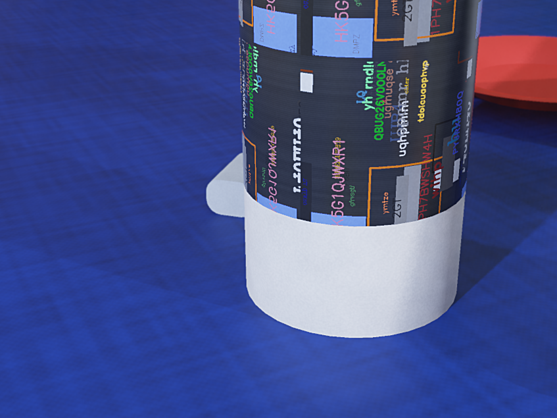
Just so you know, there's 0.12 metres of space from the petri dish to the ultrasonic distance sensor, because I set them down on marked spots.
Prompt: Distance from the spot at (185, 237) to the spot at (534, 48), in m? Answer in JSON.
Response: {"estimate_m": 0.337}

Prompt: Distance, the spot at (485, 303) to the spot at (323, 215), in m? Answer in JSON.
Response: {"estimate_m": 0.074}

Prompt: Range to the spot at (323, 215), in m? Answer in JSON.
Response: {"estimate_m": 0.264}

